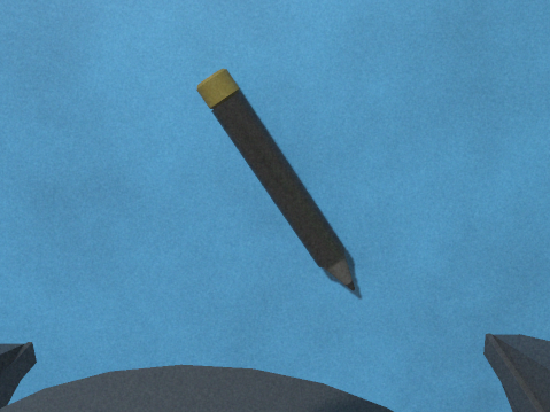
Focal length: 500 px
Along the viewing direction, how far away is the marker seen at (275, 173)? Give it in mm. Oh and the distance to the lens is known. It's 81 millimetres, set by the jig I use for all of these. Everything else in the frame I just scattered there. Depth: 81 millimetres.
